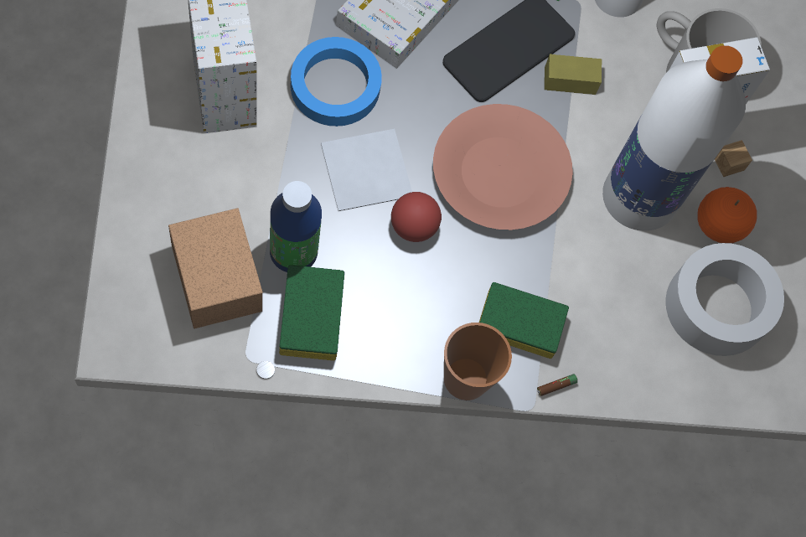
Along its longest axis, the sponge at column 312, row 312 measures 0.1 m.
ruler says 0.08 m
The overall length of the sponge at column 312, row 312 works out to 0.08 m.
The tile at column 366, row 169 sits 1.23 m from the camera.
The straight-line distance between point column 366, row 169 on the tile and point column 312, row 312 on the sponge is 0.16 m.
